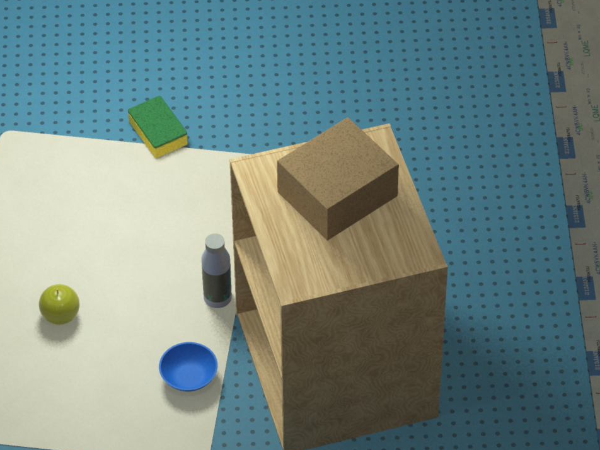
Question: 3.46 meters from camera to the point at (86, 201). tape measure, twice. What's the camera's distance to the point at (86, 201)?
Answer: 3.46 meters.

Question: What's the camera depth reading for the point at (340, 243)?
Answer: About 3.03 meters.

